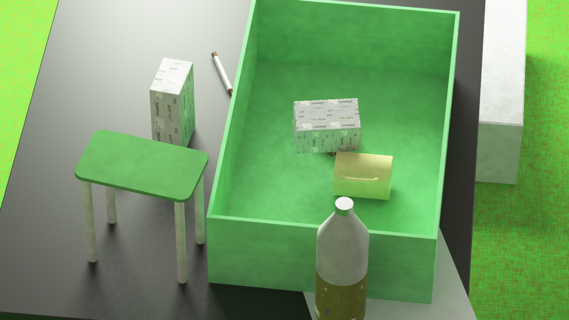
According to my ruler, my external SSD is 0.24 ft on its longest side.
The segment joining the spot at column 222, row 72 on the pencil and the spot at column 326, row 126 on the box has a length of 1.2 ft.
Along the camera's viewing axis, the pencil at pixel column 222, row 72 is 13.4 ft out.
